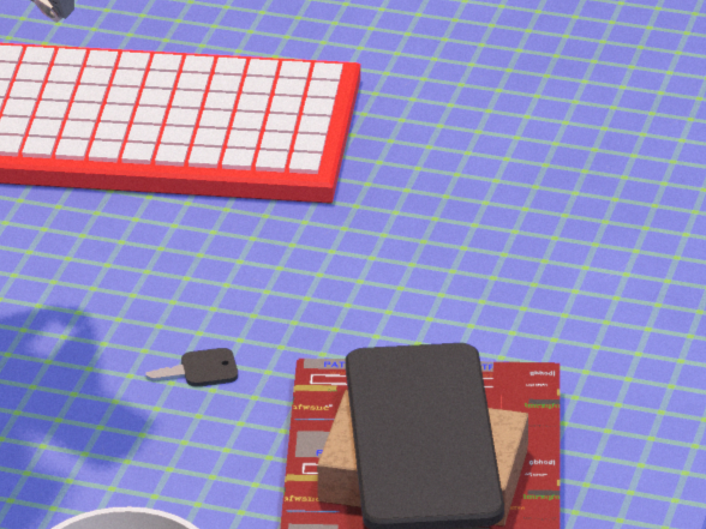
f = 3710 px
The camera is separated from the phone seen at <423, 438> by 1.82m.
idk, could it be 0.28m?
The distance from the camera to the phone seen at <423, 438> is 1.82m.
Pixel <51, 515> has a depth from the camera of 1.85m.
